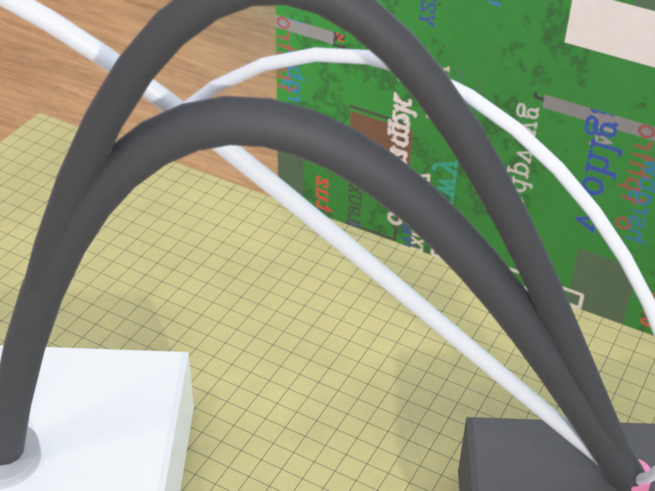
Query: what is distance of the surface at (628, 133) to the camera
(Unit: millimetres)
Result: 745 mm
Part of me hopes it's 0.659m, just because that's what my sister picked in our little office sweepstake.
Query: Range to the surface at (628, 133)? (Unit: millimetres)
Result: 745 mm
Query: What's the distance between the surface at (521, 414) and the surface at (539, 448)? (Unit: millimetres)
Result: 59 mm
